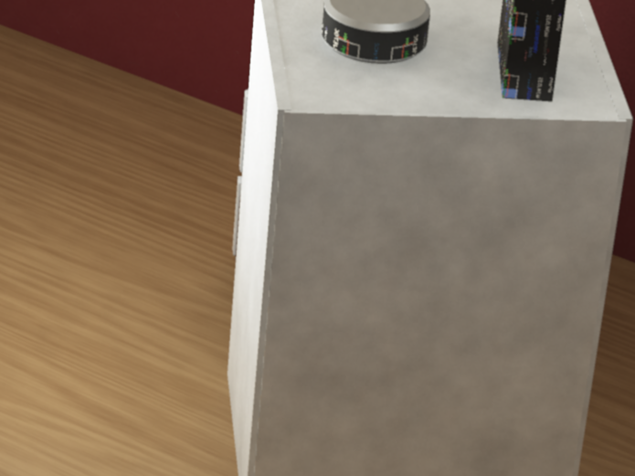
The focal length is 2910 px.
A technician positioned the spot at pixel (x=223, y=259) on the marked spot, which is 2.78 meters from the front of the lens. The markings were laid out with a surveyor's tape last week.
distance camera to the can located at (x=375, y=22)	2.29 meters
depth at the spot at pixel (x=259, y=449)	2.38 meters
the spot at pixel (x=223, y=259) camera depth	2.78 meters
